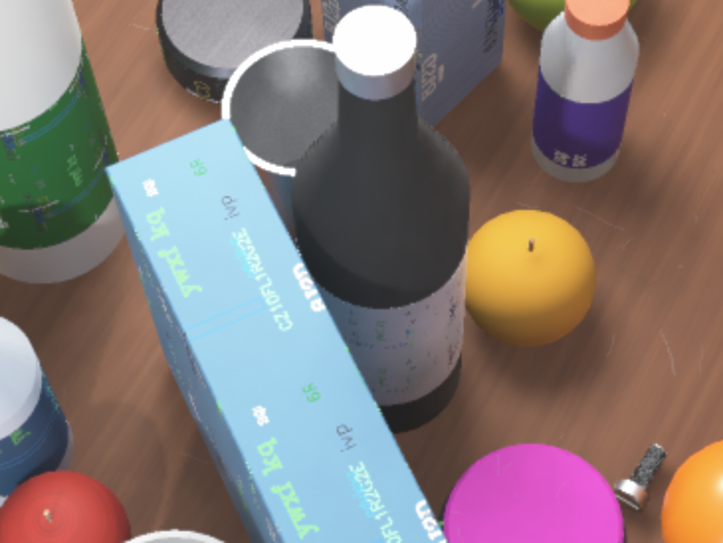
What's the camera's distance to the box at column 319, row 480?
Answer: 27.6 in
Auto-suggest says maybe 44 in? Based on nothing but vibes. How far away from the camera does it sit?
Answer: 27.6 in
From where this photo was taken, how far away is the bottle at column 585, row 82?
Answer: 35.2 in
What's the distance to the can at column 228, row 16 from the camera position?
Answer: 39.1 in
